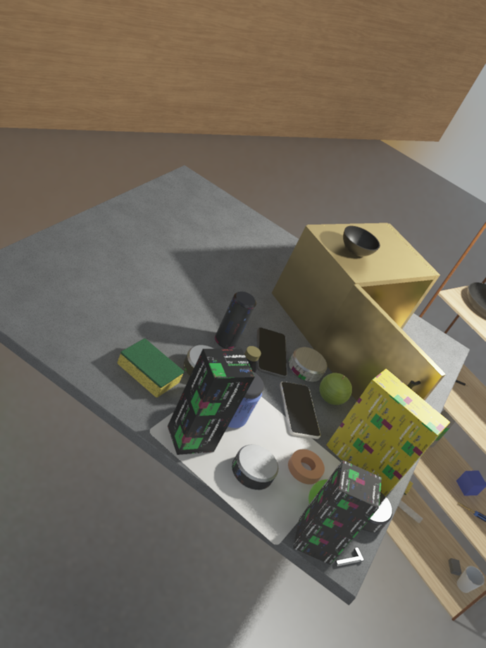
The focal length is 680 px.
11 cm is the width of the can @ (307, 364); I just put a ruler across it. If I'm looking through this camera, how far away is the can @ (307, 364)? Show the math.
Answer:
Real span = 11.0 cm, as given
Endpoints: (291, 355), (323, 373)
Apparent span = √((323 − 291)² + (373 − 355)²) = 37 px
Distance from the camera = focal length × real span / apparent span = 680 × 11.0 / 37 = 202.2 cm
